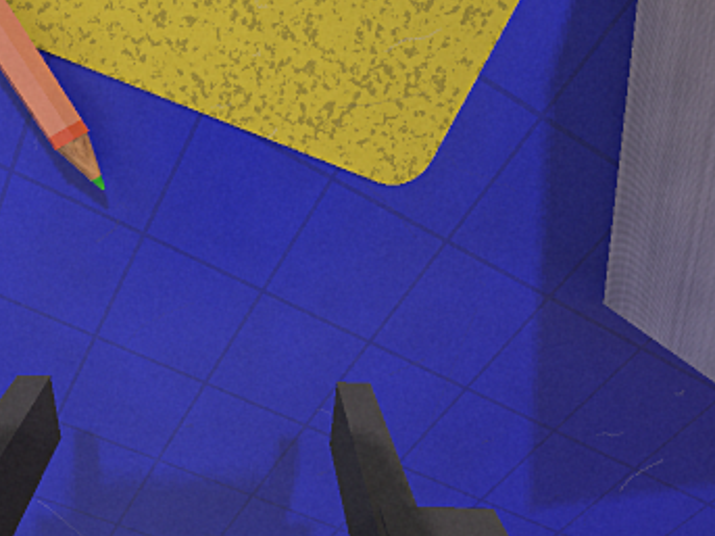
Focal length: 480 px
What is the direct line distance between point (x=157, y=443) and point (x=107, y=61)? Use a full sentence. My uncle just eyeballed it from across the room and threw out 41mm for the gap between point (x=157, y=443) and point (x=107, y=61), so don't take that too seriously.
The distance from point (x=157, y=443) to point (x=107, y=61) is 126mm.

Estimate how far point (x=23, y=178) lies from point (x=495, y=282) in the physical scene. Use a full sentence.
Between point (x=495, y=282) and point (x=23, y=178), the distance is 140mm.

